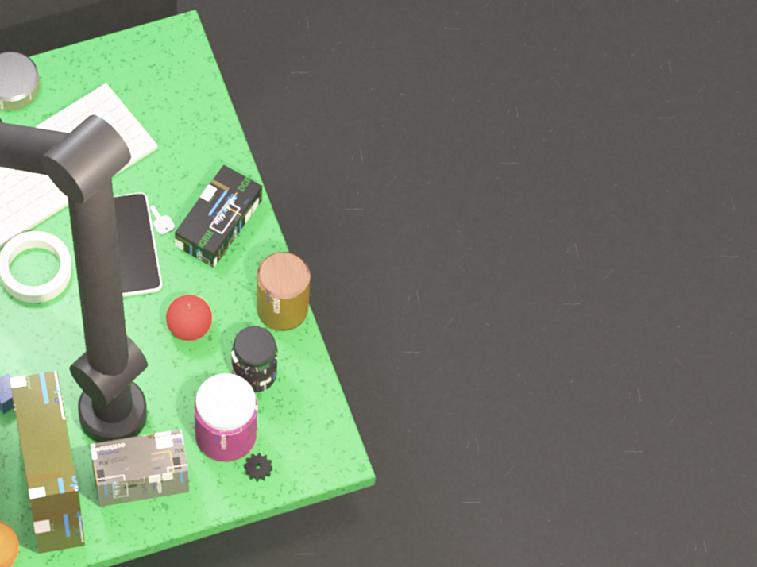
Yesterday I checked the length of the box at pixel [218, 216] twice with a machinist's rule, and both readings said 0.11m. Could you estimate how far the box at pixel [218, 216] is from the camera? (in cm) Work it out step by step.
True size = 11.0 cm (given)
Edges: (190, 255), (245, 177)
Size in pixels = sqrt((245 - 190)**2 + (255 - 177)**2) = 95 px
Focal length ~ 2990 px
Depth = focal length * true size / size in pixels = 2990 * 11.0 / 95 = 346.2 cm
